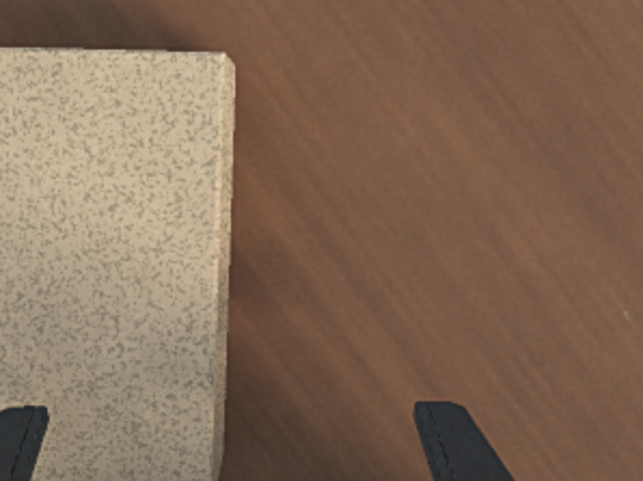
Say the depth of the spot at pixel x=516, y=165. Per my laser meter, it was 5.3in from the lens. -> 5.3in
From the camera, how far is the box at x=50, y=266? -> 4.2in
